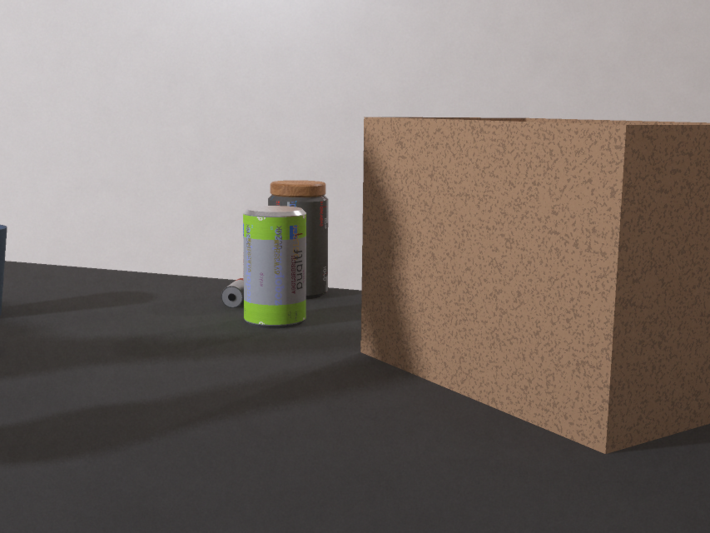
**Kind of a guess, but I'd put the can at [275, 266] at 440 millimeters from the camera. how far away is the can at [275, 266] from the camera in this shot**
928 millimeters.

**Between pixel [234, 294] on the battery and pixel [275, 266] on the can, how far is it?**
121 millimeters.

